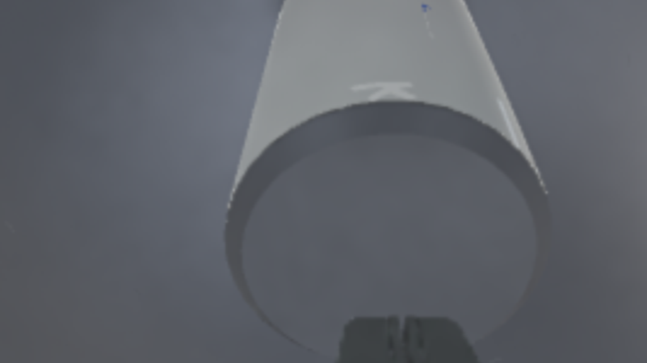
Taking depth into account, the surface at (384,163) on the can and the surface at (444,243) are 21 millimeters apart.
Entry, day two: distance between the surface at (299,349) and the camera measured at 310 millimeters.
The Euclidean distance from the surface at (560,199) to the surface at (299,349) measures 130 millimeters.
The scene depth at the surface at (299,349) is 310 millimeters.
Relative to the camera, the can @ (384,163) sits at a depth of 121 millimeters.
